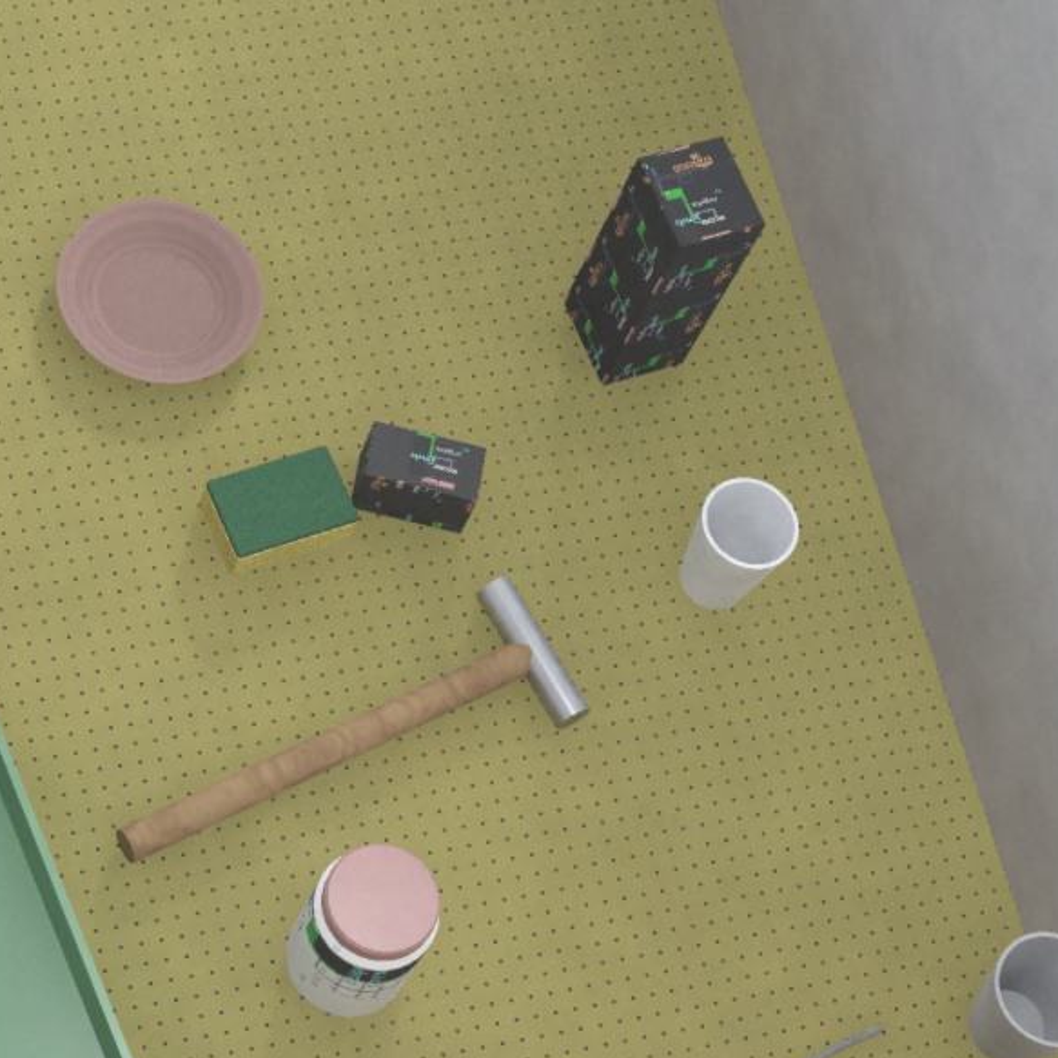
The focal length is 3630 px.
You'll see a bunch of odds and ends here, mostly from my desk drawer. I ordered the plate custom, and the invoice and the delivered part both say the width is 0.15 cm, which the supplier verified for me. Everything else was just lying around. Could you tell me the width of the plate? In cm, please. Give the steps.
0.15 cm can't be right, so I'll go by the picture.
Depth ≈ 256.5 cm
Opposite edges: (57, 291), (262, 291)
Span in pixels = 262 - 57 = 205 px
Real span = depth · span in pixels / focal length = 256.5 · 205 / 3630 = 14.5 cm
